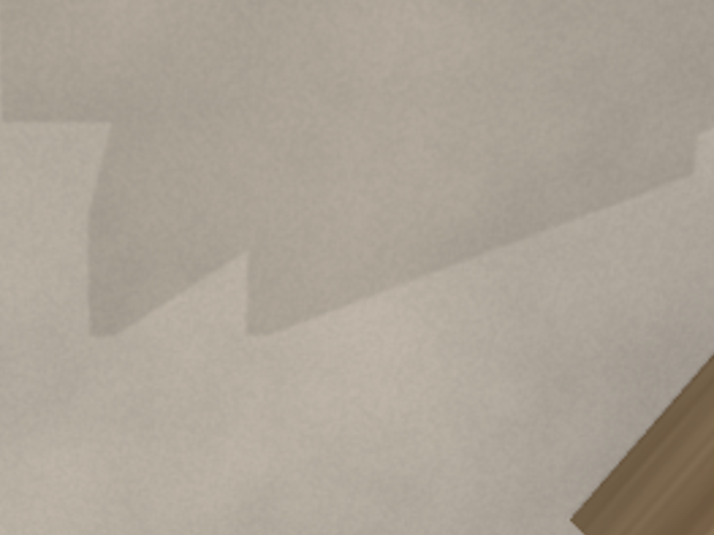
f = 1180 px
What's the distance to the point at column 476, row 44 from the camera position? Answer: 0.162 m
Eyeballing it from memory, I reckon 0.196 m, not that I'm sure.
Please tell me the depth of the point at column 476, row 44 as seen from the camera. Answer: 0.162 m
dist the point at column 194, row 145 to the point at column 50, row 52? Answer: 0.022 m
